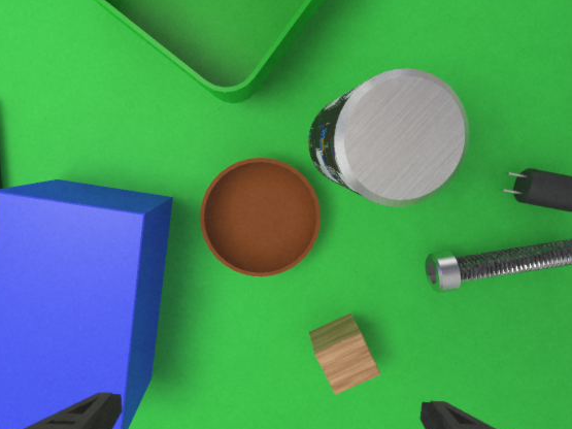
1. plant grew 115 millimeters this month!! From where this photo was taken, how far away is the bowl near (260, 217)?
Approx. 324 millimeters.
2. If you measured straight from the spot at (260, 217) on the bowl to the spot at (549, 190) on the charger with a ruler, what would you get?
Approx. 213 millimeters.
